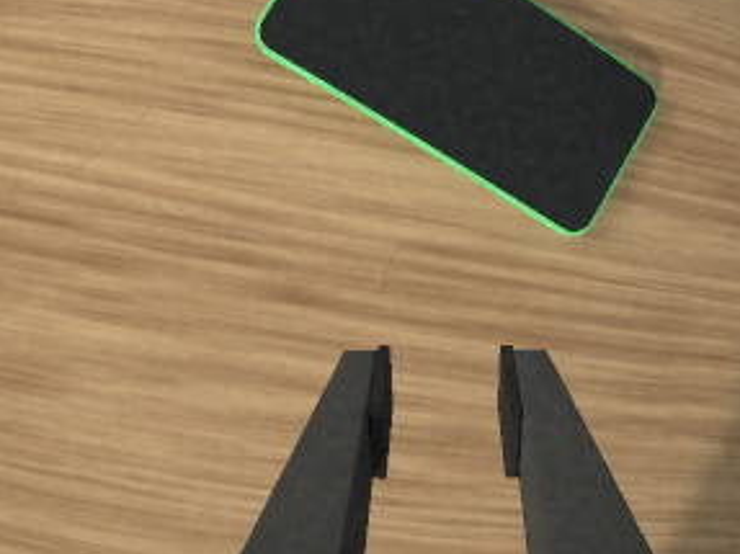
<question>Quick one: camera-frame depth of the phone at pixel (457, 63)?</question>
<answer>Maybe 0.29 m.</answer>
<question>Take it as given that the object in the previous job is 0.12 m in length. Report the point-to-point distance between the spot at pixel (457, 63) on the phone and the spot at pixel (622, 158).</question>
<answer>The distance is about 0.08 m.</answer>
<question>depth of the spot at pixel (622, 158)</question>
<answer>I'd estimate 0.3 m.</answer>
